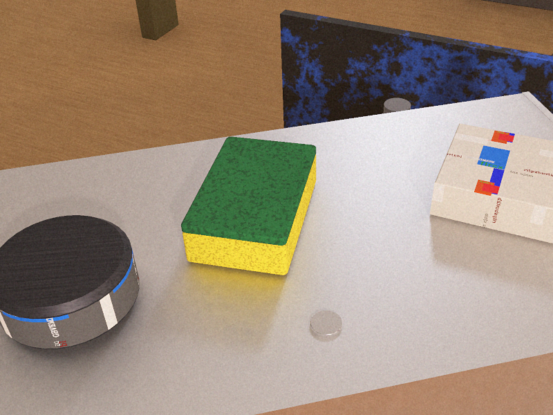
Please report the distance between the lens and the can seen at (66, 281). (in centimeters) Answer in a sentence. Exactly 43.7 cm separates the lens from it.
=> Measured from the camera, the can seen at (66, 281) is 43.7 cm away.
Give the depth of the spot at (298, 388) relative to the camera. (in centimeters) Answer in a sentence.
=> The distance from the camera to the spot at (298, 388) is 41.5 cm.
